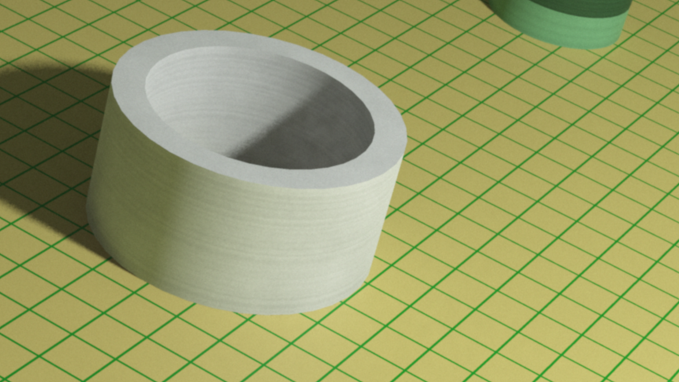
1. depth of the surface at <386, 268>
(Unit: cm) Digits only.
72.5
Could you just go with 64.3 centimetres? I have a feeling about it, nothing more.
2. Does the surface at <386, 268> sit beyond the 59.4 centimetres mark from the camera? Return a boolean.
True
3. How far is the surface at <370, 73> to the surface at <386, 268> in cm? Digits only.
13.7
